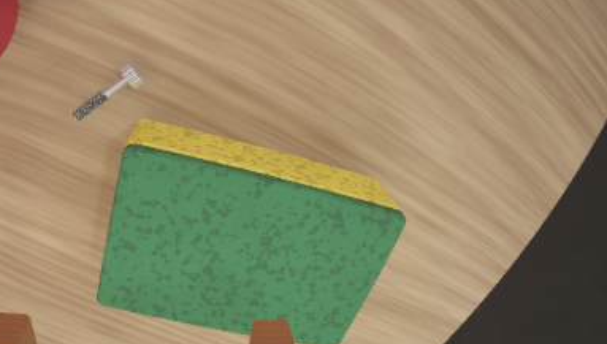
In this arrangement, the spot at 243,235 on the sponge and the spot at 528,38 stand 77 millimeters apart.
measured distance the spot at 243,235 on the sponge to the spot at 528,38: 77 millimeters
